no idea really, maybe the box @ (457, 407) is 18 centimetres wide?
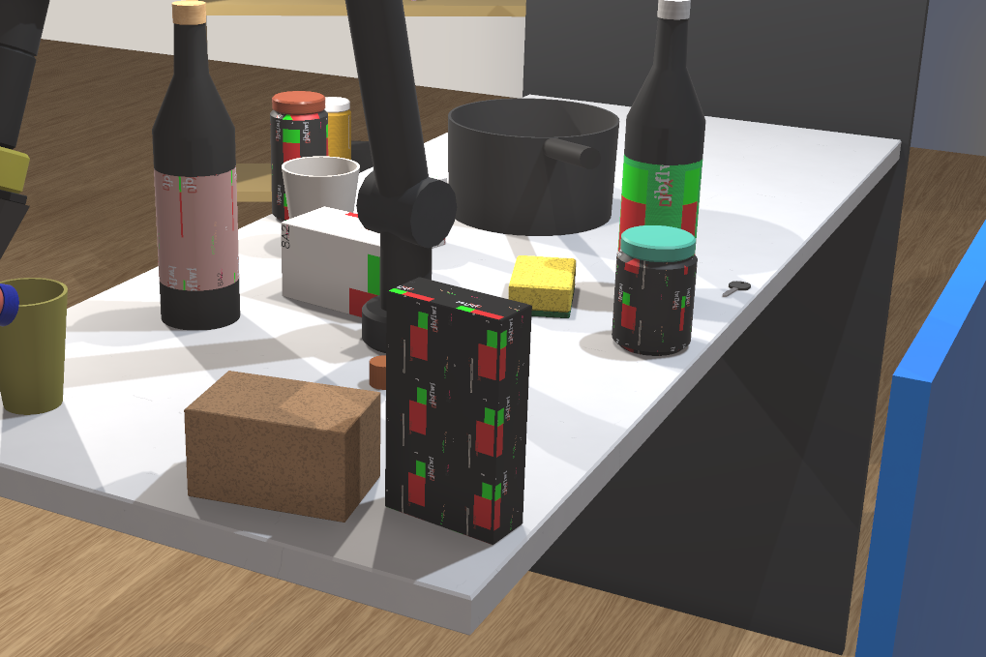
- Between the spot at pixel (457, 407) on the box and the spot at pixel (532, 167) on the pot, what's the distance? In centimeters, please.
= 69.7
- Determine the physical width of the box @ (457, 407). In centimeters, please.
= 10.2
